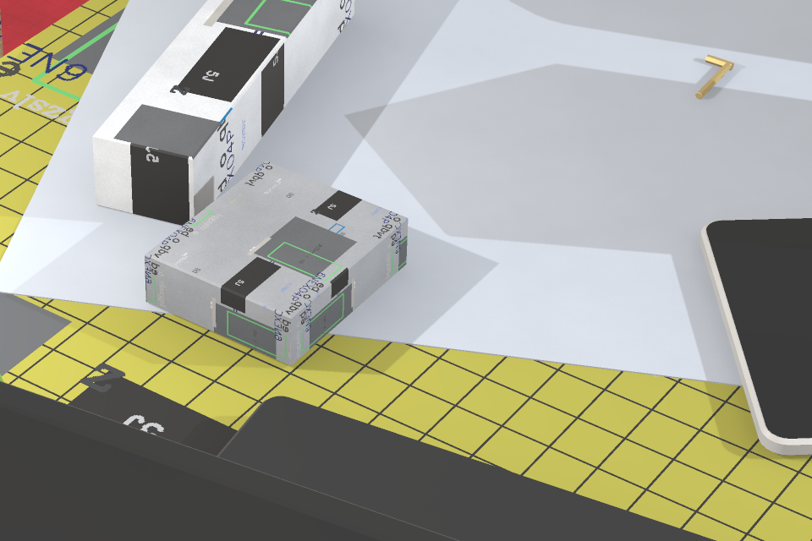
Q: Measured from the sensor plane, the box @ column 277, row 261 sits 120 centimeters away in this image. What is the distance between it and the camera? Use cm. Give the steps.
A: Distance from the camera ~ 120.0 cm (given)
No estimate is needed, so the answer is 120.0 cm.
